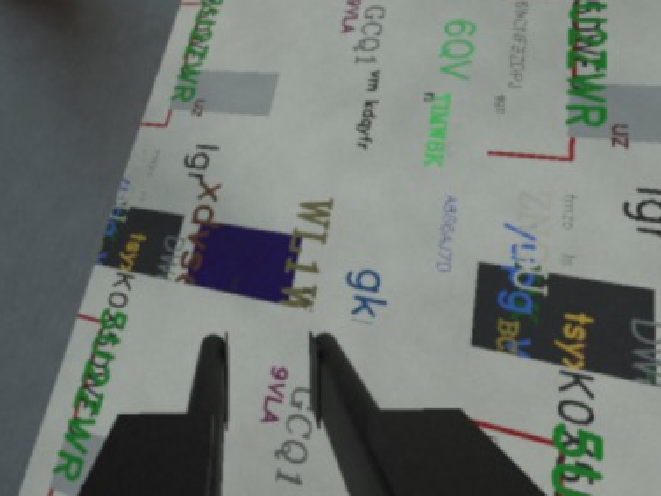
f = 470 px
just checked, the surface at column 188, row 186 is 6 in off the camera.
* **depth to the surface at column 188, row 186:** 6 in.
